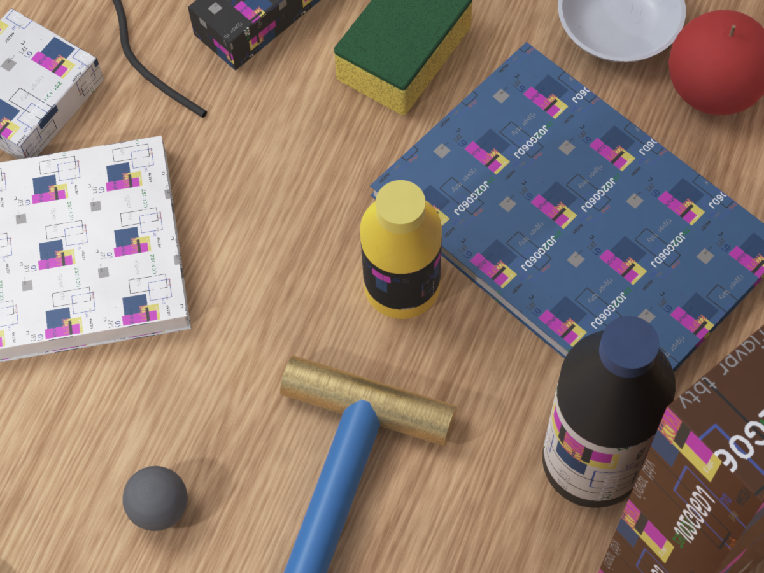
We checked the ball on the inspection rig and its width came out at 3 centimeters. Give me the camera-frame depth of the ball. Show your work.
True span ≈ 3.0 cm (your figure)
Opposite edges: (122, 498), (187, 498)
Span in the image = 187 − 122 = 65 px
Focal length ≈ 1540 px
Distance from the camera = focal length × true span ÷ span in the image = 1540 × 3.0 ÷ 65 = 71.1 cm
